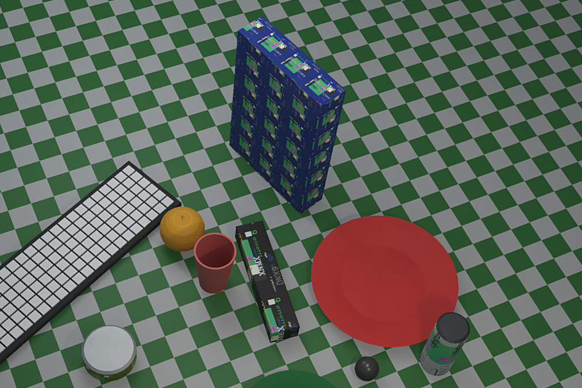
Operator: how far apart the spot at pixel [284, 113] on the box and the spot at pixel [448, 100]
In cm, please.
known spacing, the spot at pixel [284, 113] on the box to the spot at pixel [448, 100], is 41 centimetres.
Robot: 41
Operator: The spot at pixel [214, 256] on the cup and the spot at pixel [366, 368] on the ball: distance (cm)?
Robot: 28
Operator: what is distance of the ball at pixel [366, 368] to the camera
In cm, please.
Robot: 142
